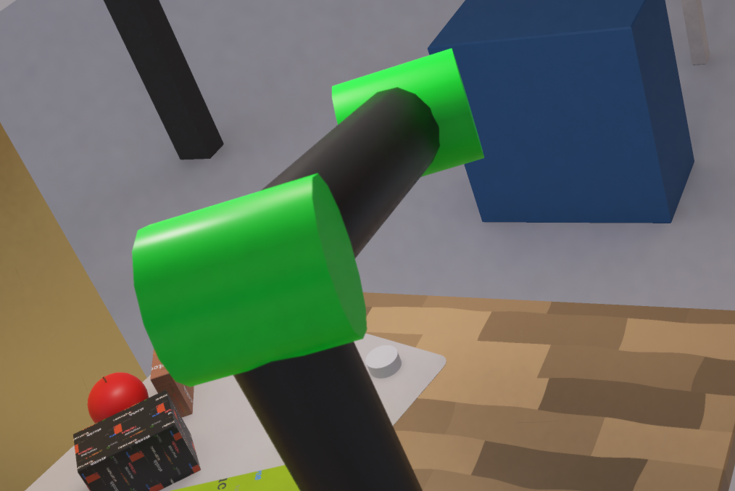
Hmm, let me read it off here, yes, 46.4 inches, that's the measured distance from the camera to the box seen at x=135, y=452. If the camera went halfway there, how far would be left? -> 23.2 inches.
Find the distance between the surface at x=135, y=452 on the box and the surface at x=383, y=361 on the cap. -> Approx. 12 inches.
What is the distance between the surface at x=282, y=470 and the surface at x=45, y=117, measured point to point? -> Approx. 149 inches.
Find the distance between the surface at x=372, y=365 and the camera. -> Approx. 49.1 inches.
